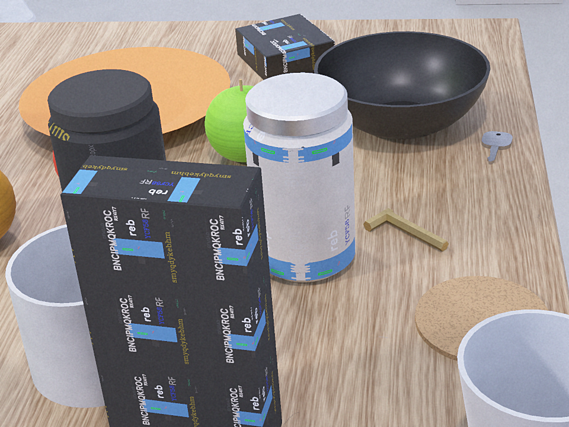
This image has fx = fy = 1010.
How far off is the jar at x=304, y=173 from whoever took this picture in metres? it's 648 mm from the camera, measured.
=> 0.648 meters
